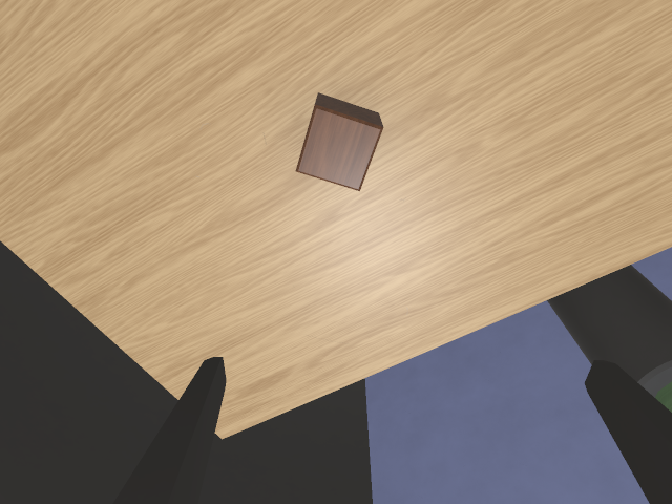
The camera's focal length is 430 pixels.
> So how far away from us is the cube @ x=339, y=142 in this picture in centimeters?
22.9
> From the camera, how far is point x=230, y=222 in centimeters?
29.4
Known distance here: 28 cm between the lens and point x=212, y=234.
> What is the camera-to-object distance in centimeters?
28
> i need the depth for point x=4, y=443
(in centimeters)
164.3
